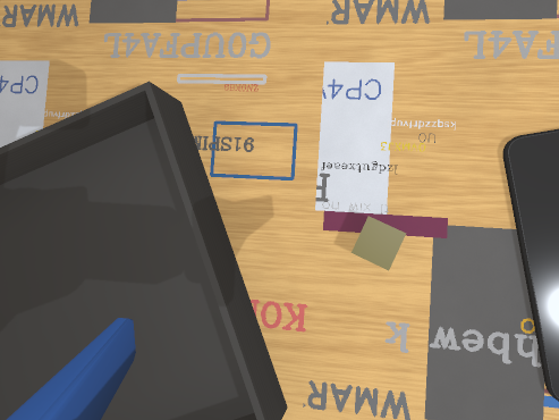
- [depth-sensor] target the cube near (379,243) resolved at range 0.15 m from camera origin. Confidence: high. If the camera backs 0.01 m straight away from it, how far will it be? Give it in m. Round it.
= 0.16
